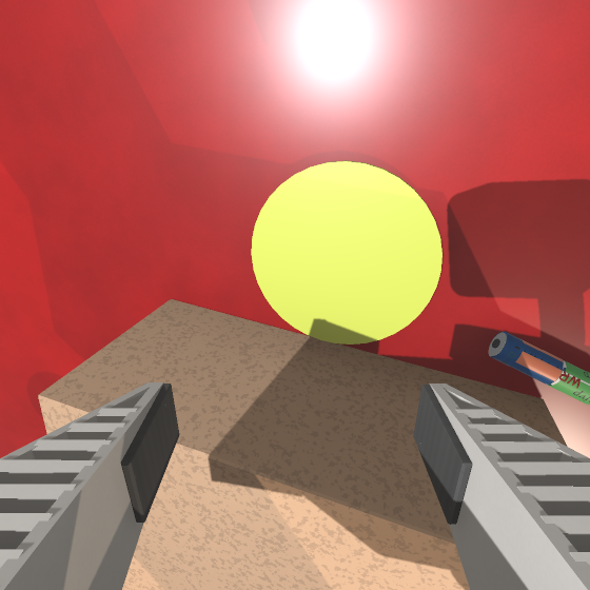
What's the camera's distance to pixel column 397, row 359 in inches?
8.1
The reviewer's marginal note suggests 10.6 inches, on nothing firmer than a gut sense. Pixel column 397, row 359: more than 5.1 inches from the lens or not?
Yes.
